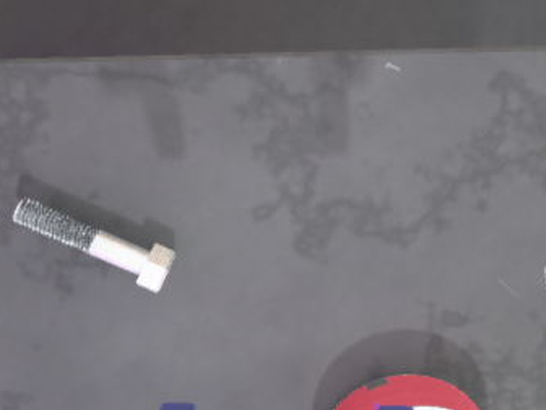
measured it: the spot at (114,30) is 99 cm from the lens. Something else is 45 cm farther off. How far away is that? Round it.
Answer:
That comes to 144 cm.
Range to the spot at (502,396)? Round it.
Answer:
31 cm.
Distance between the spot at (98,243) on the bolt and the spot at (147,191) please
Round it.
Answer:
3 cm
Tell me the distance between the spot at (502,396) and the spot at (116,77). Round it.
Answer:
I get 26 cm.
